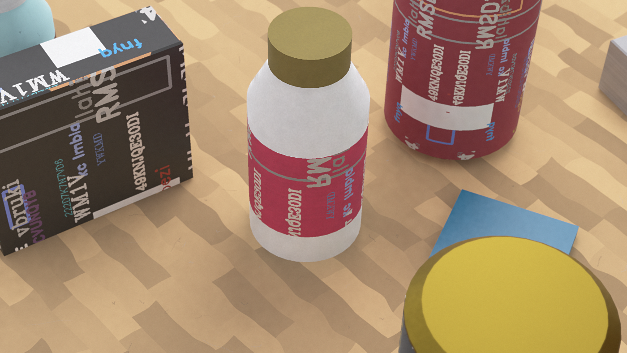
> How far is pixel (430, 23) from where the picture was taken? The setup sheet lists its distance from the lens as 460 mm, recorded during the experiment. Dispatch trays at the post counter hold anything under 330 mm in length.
I'll go with the given 460 mm.
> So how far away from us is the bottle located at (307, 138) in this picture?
It's 422 mm away.
